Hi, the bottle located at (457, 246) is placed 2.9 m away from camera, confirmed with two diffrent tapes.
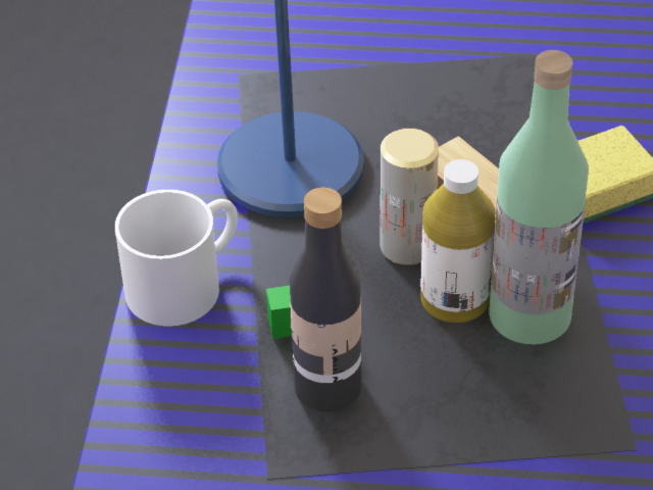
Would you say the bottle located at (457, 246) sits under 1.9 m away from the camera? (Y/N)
N
